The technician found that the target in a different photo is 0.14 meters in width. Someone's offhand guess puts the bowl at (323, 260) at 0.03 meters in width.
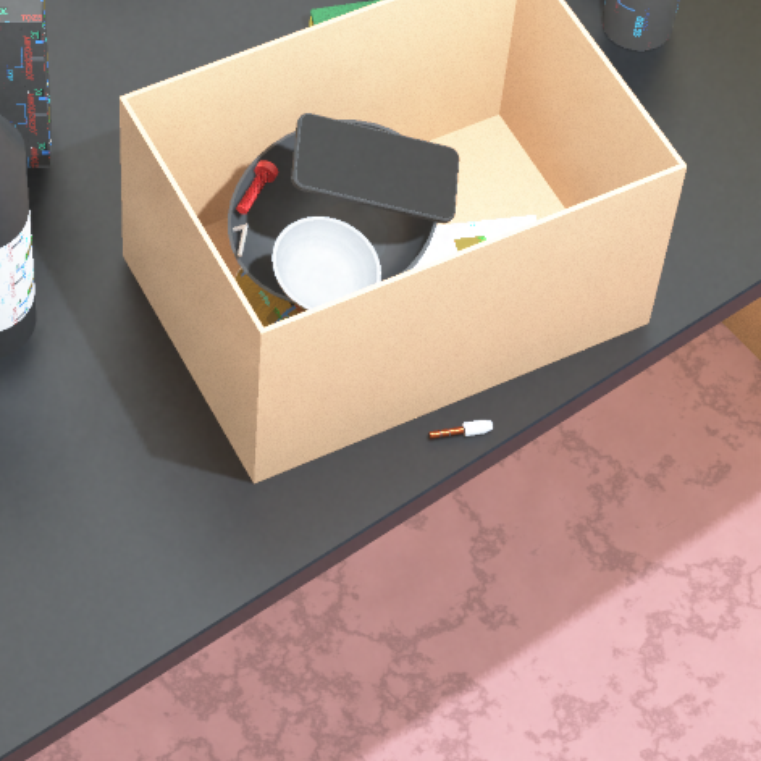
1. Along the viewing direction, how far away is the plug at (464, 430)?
Roughly 2.35 meters.
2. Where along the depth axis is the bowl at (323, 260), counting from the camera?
Roughly 2.29 meters.
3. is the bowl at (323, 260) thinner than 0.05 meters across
No.
